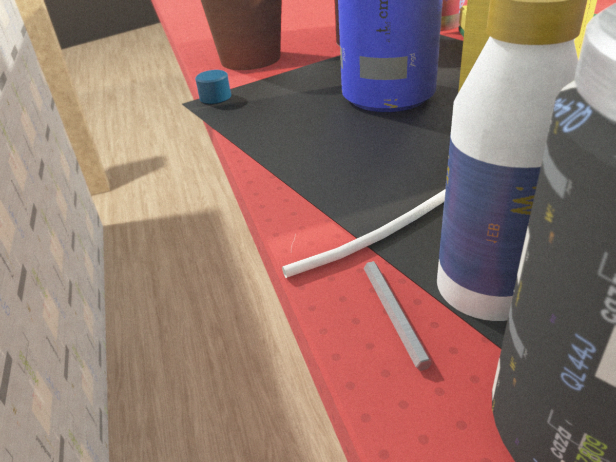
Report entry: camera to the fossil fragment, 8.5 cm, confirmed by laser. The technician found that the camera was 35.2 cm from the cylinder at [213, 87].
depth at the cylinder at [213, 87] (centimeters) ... 35.2
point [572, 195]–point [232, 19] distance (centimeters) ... 34.4
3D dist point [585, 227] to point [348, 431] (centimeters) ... 9.6
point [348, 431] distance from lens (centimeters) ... 15.5
